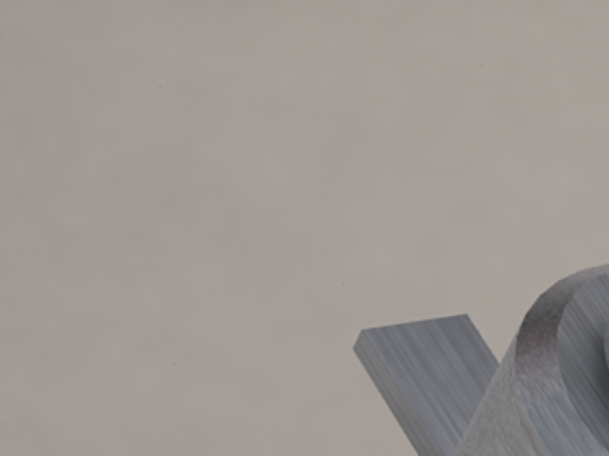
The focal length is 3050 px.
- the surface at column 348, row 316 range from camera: 193.1 cm.
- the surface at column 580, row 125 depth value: 200.6 cm.
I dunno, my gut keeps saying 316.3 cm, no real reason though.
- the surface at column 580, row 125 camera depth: 200.6 cm.
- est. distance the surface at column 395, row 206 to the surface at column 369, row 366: 145.3 cm.
